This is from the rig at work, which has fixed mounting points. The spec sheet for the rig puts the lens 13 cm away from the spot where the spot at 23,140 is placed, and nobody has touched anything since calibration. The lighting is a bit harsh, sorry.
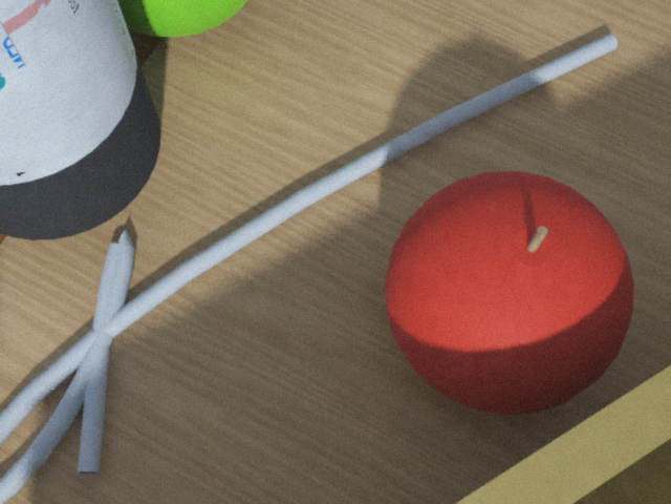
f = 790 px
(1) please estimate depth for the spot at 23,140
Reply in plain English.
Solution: In camera coordinates, the spot at 23,140 has a depth of 13 cm.
